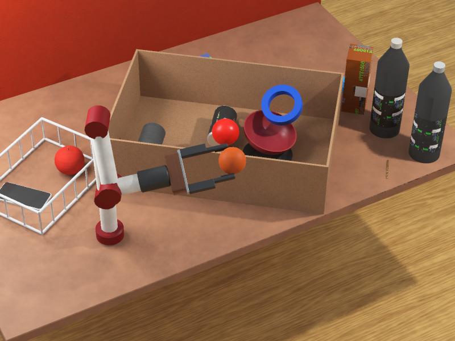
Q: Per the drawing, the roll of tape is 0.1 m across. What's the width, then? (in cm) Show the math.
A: Real size: about 10.0 cm (given)
Answer: 10.0 cm
